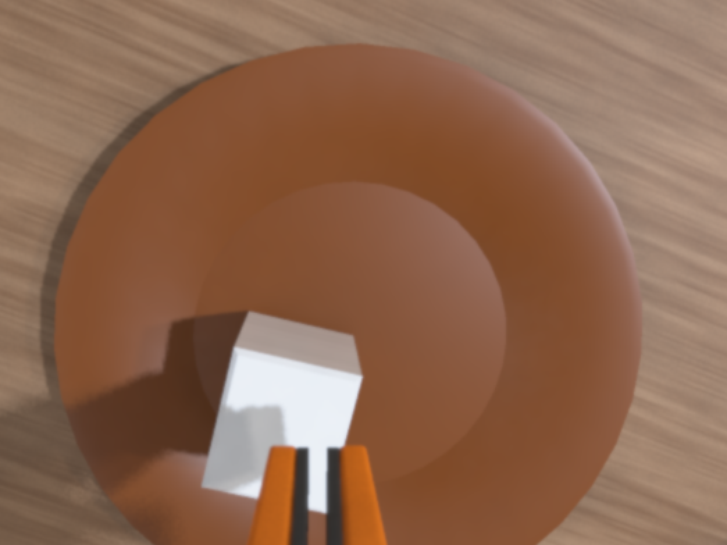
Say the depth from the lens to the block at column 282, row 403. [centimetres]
15.3 centimetres
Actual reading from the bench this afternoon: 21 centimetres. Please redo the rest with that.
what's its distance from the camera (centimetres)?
21 centimetres
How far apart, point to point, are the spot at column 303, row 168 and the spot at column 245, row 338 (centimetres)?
6.8 centimetres
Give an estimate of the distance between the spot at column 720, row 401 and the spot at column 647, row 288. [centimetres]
6 centimetres
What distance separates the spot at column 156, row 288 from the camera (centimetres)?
24.6 centimetres
